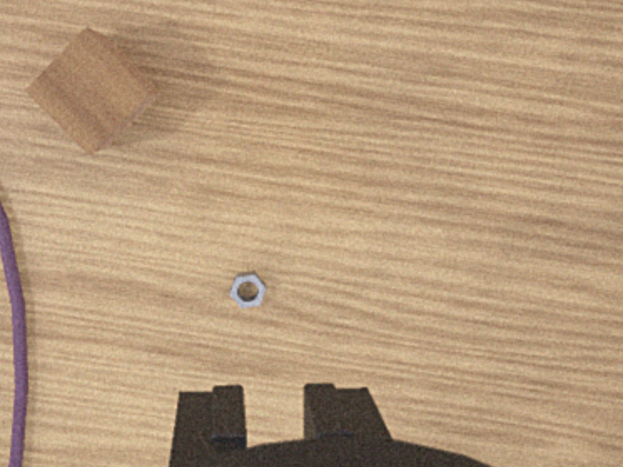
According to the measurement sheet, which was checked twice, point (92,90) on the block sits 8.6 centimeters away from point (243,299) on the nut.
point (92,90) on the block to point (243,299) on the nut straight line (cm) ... 8.6
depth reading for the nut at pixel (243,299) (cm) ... 21.8
